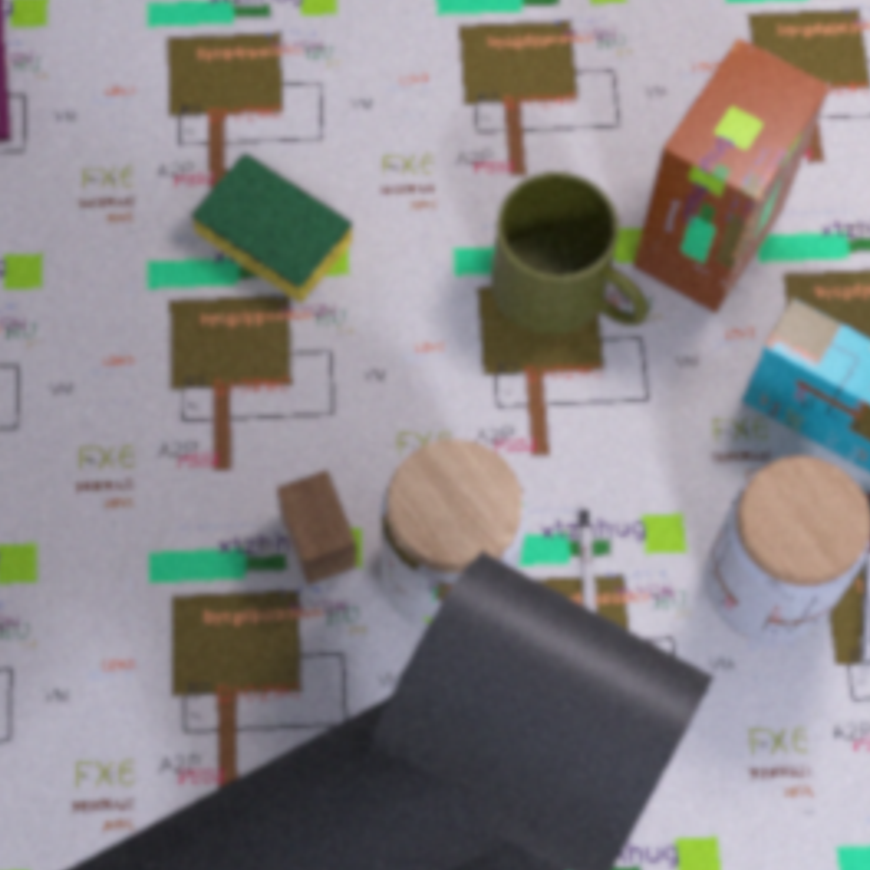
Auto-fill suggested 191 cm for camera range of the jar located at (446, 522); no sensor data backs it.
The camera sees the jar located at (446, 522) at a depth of 113 cm.
